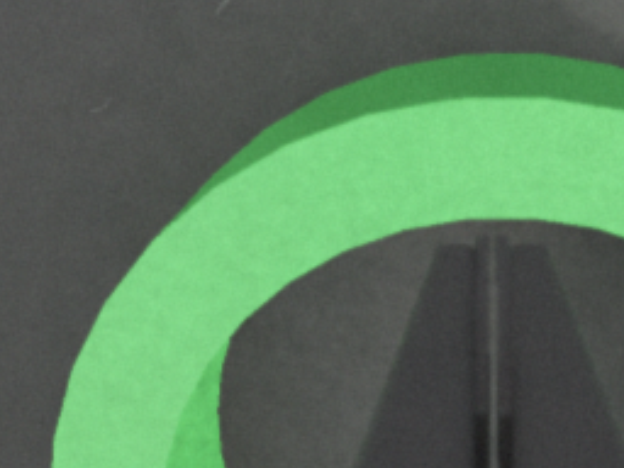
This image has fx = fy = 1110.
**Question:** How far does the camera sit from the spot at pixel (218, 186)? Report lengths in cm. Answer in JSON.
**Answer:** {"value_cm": 11.4}

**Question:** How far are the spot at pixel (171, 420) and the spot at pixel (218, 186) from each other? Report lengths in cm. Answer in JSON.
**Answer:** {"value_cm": 2.7}

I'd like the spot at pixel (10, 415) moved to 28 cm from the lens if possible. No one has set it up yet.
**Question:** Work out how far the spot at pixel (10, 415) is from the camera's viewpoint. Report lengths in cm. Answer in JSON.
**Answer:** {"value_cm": 15.6}

